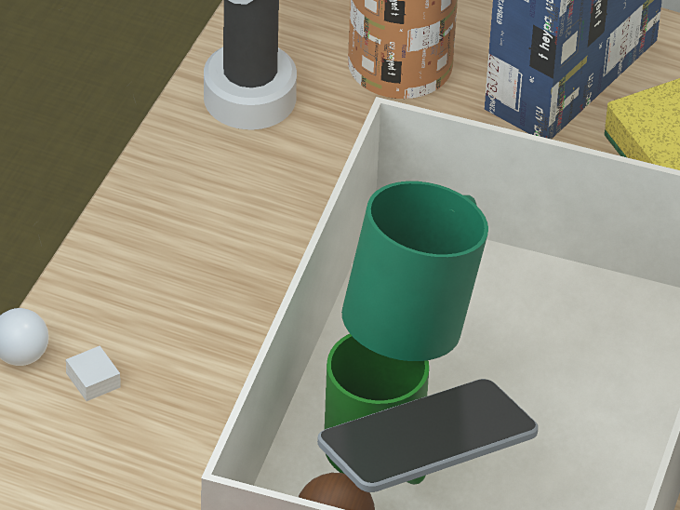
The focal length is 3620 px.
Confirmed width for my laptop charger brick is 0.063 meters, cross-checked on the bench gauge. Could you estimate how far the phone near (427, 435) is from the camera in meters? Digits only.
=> 2.54
